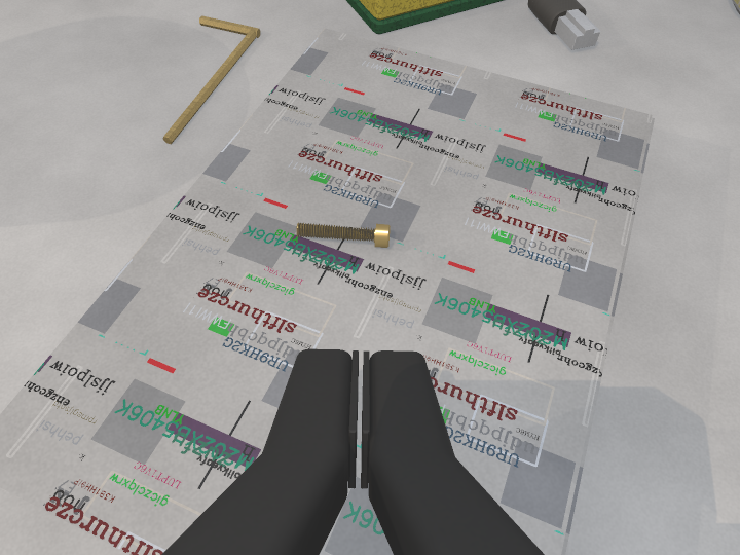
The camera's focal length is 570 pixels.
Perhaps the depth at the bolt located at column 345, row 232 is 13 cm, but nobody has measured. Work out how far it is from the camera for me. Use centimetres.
15
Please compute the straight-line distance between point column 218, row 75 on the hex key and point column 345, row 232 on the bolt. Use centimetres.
11.4
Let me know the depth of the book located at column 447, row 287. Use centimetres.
14.6
